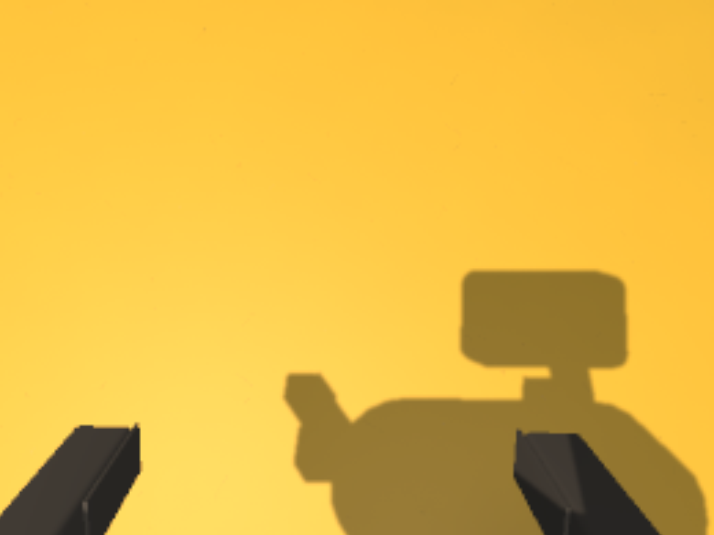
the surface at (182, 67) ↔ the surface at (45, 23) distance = 8.3 cm
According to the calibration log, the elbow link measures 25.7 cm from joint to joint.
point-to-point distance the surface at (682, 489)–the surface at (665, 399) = 3.8 cm
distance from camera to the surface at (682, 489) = 27.6 cm
